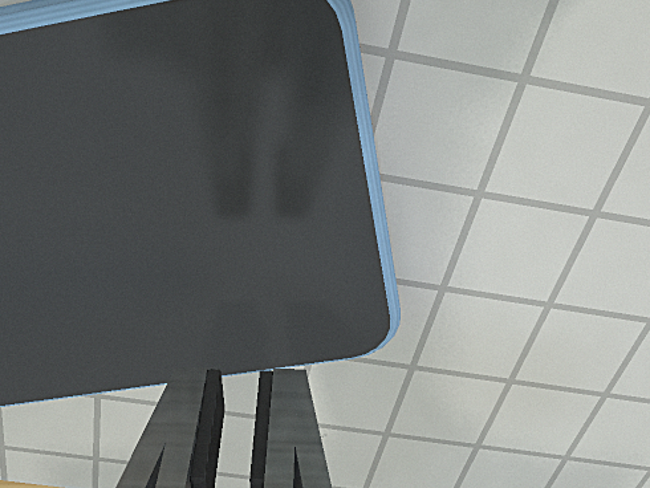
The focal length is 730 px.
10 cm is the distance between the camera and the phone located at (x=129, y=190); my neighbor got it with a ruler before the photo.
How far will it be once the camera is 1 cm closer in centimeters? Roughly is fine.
9 cm
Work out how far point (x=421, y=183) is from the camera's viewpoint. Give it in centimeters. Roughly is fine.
11 cm
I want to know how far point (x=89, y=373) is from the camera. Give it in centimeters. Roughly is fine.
12 cm
